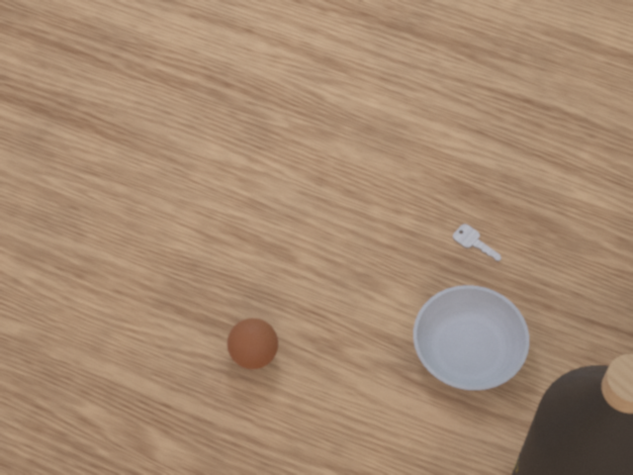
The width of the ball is 41 mm.
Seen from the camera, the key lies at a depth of 1123 mm.
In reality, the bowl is 95 mm wide.
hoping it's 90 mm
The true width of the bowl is 95 mm.
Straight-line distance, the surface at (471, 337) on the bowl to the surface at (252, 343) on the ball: 188 mm.
